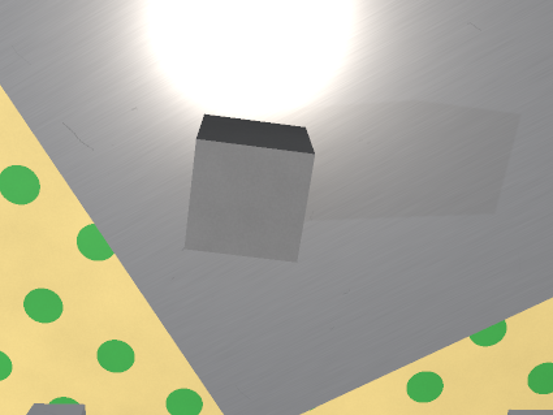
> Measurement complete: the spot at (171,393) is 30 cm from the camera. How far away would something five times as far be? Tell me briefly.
Going by the figure you gave, it's 150 cm.
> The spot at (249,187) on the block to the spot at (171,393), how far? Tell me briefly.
12 cm
